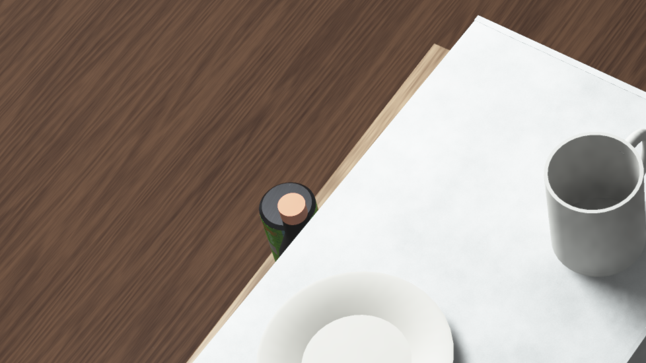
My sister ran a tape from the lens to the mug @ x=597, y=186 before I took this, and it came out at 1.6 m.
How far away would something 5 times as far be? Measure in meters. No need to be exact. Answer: 8 m.
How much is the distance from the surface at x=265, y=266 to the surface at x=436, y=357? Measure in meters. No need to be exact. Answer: 0.8 m.
